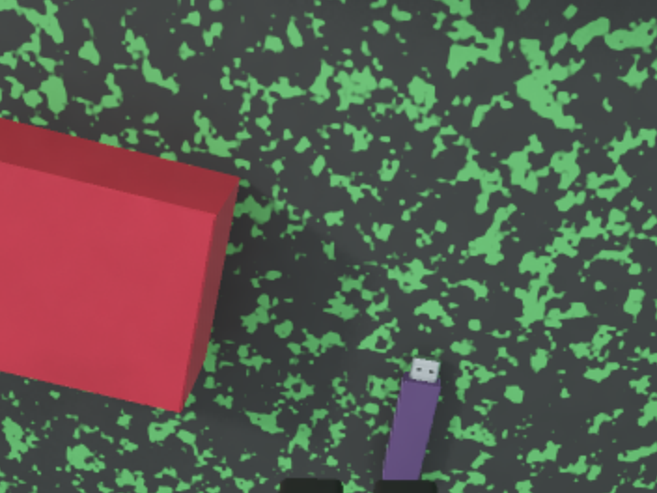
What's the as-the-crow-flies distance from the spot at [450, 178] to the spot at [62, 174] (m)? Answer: 0.096 metres
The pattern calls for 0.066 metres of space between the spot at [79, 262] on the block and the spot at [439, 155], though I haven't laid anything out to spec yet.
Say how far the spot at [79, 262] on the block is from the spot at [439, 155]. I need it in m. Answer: 0.094 metres
